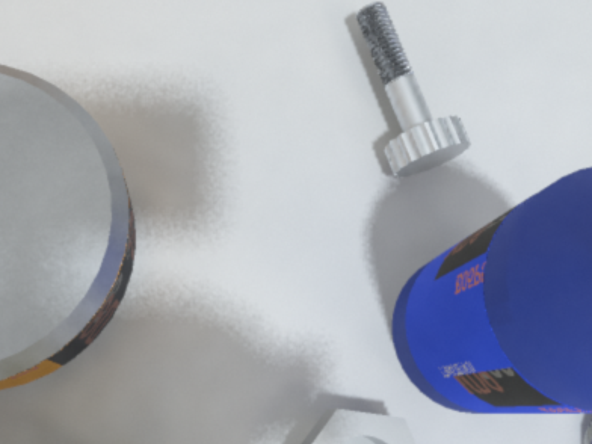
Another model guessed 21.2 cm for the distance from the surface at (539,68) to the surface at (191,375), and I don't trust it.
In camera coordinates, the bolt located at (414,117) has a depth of 22.8 cm.
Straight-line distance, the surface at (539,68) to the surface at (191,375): 15 cm.
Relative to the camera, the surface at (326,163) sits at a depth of 23.8 cm.
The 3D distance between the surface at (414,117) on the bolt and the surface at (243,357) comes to 8.7 cm.
